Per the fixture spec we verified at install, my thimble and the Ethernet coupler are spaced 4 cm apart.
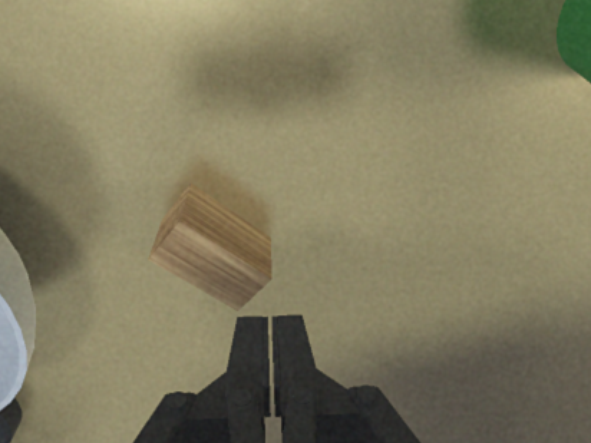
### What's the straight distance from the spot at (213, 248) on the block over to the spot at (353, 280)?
approx 10 cm

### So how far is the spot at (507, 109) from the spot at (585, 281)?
~13 cm

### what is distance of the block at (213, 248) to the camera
That's 20 cm.

